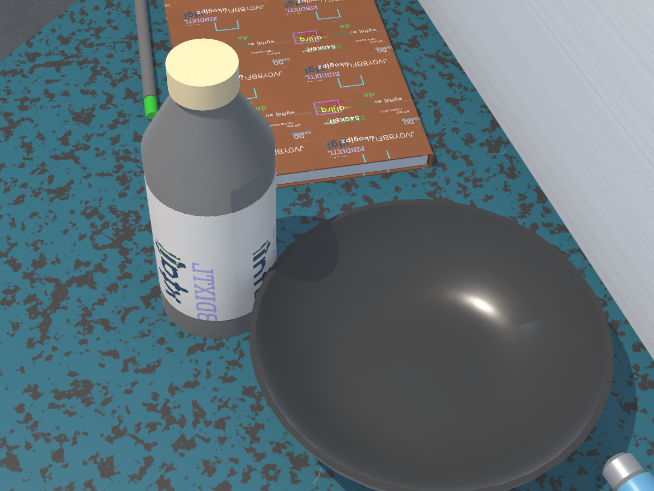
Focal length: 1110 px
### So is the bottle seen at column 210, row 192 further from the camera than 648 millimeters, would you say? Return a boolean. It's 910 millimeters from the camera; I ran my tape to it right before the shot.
True.

